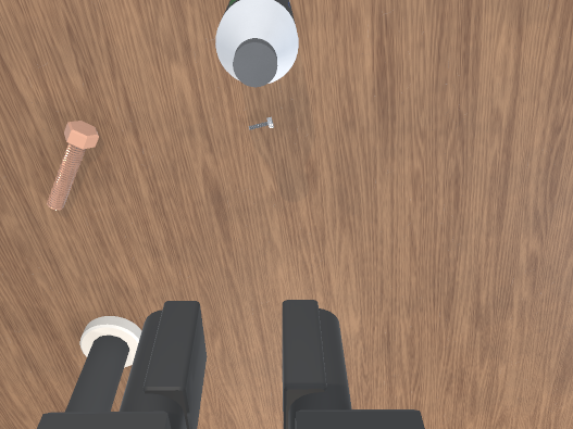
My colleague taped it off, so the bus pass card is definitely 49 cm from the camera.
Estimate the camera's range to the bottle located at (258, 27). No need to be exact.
34 cm
